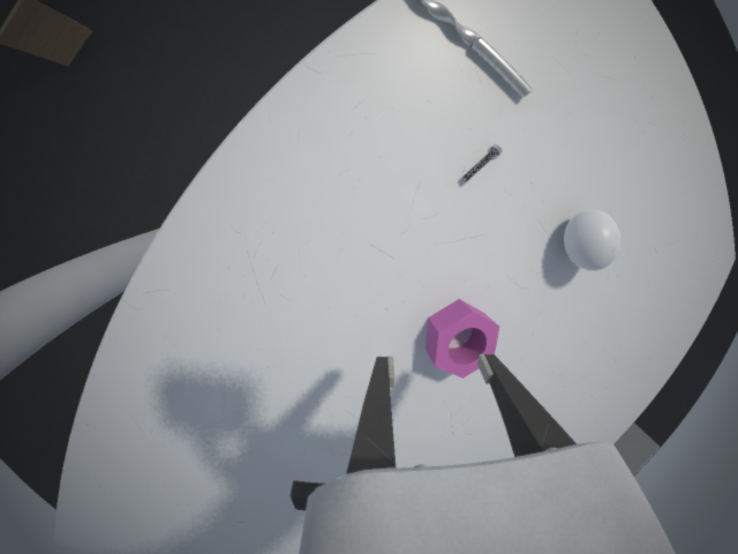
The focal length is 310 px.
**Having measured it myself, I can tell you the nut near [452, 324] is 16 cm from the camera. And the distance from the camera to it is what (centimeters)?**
16 cm

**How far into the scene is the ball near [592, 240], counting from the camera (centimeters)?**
14.4 cm

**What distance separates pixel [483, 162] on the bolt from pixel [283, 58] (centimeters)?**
105.3 cm

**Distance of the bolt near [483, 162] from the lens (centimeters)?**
15.2 cm

